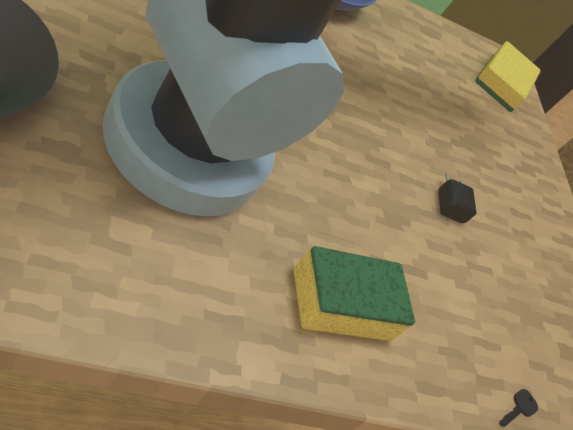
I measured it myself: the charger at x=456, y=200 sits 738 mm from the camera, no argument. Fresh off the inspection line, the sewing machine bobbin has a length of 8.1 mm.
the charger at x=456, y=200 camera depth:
738 mm.
